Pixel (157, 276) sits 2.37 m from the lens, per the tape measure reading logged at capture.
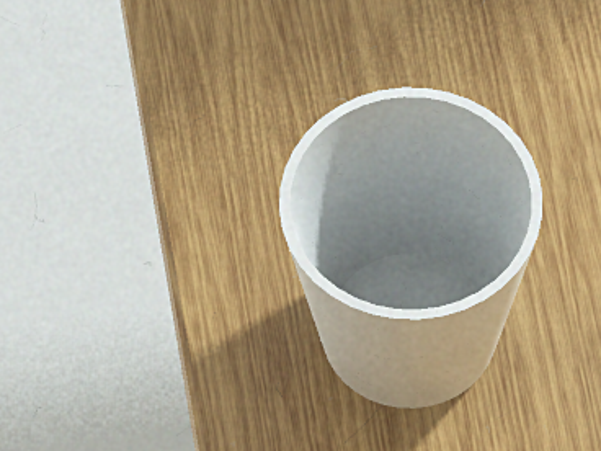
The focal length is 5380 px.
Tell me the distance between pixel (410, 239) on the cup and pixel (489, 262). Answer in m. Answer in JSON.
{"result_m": 0.03}

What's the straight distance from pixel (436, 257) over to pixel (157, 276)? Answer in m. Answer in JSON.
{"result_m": 0.79}

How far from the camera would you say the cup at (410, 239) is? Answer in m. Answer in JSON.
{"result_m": 1.58}

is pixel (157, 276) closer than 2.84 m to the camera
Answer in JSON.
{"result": true}

